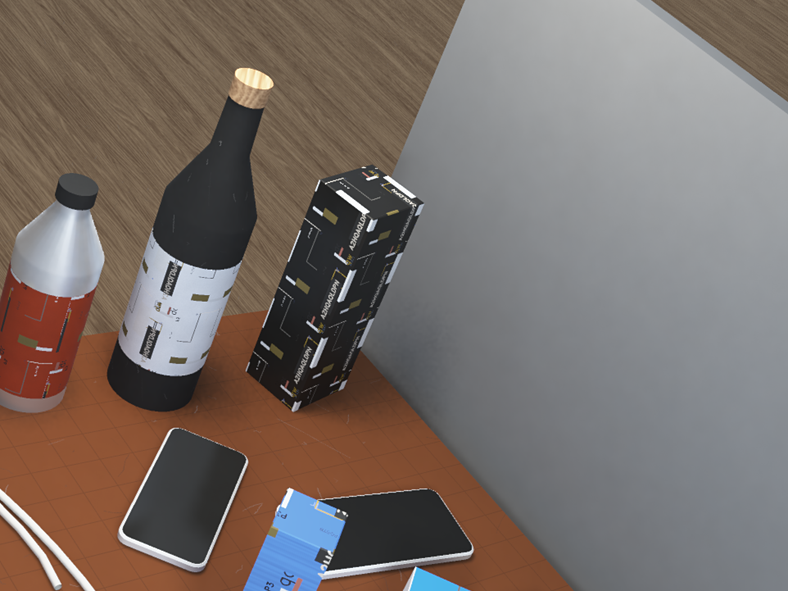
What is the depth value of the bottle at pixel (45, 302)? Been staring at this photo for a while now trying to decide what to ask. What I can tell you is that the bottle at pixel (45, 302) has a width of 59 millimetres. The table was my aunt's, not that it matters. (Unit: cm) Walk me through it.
Real span ≈ 5.9 cm (your figure)
Edge pixels: (5, 279), (90, 305)
Span in pixels = √((90 - 5)² + (305 - 279)²) = 89 px
Focal length ≈ 1450 px
Depth = focal length · real span / span in pixels = 1450 · 5.9 / 89 = 96.1 cm
